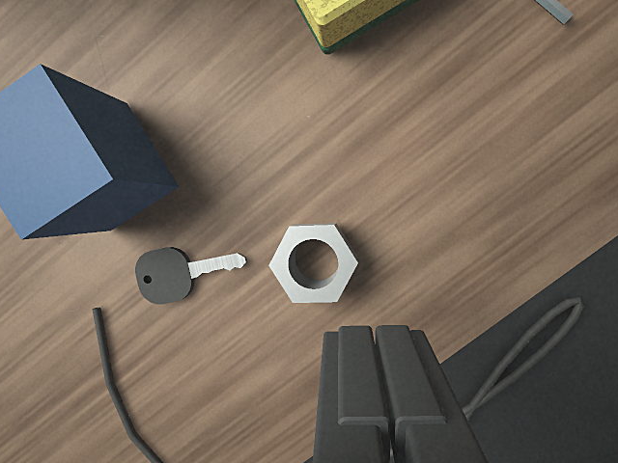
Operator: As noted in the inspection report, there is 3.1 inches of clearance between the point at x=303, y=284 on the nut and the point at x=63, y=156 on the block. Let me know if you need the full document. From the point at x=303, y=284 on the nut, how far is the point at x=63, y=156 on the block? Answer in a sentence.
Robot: You said it's 3.1 inches.
